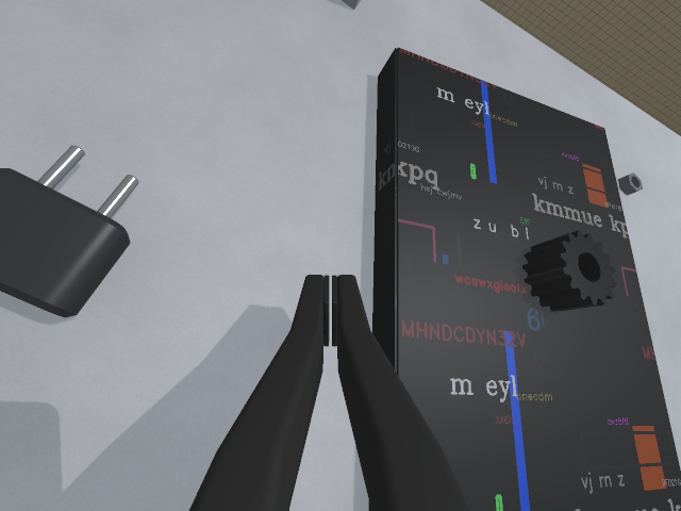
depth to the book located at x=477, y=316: 5.7 inches.
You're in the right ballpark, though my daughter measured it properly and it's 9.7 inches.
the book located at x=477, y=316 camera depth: 9.7 inches.
